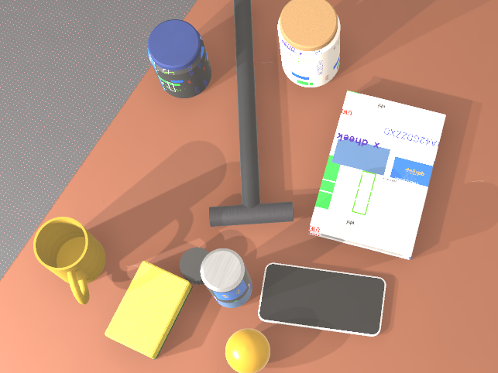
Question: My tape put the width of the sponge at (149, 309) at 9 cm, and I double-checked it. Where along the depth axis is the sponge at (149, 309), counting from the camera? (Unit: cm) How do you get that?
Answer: Physical size = 9.0 cm (your figure)
Edge pixels: (124, 296), (174, 322)
Size in the image = sqrt((174 - 124)^2 + (322 - 296)^2) = 56 px
Focal length: about 1060 px
Depth = focal length * physical size / size in the image = 1060 * 9.0 / 56 = 170.4 cm
